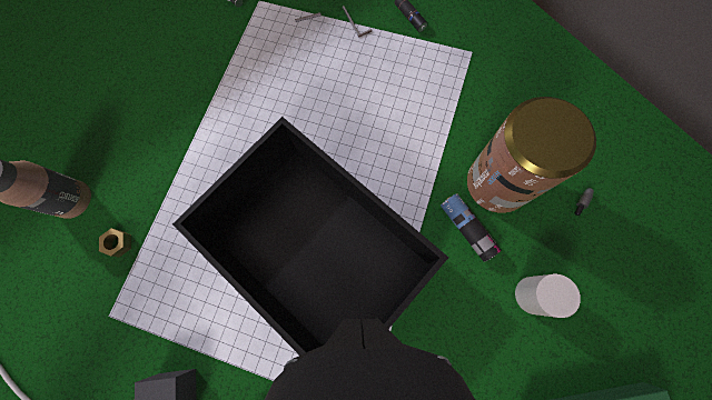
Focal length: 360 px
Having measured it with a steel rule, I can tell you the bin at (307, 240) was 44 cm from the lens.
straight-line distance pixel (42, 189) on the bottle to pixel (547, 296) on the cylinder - 57 cm
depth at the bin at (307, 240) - 44 cm
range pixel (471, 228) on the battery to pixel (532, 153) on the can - 13 cm
